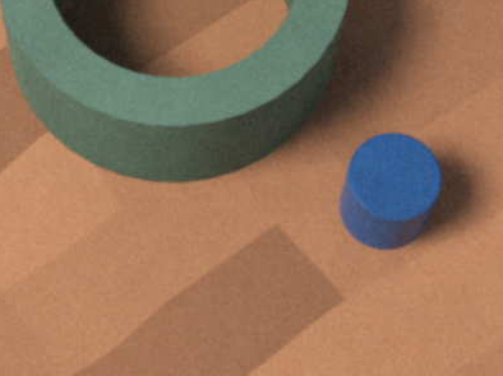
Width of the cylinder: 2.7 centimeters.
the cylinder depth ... 51.8 centimeters
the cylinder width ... 2.7 centimeters
